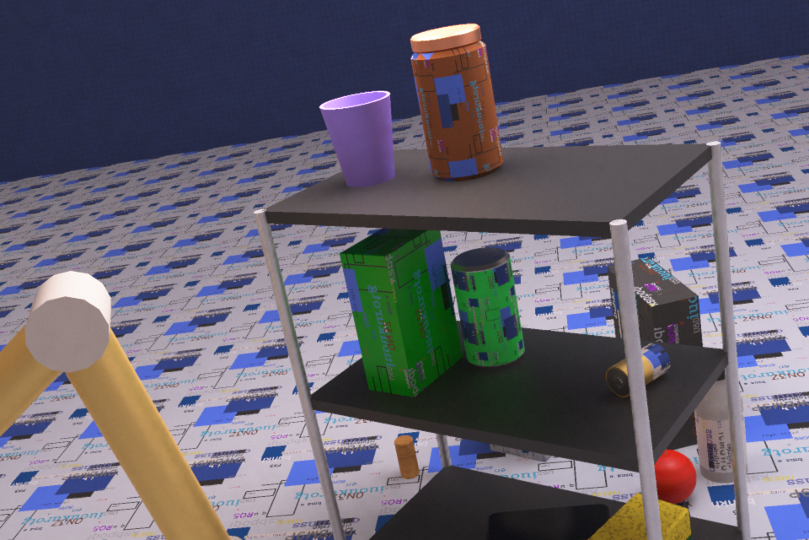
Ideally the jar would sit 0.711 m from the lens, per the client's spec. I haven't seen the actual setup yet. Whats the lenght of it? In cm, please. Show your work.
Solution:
Depth ≈ 96.6 cm
Opposite edges: (444, 28), (470, 179)
Size in pixels = √((470 − 444)² + (179 − 28)²) = 153 px
Focal length ≈ 980 px
Physical size = depth × size in pixels ÷ focal length = 96.6 × 153 ÷ 980 = 15.1 cm
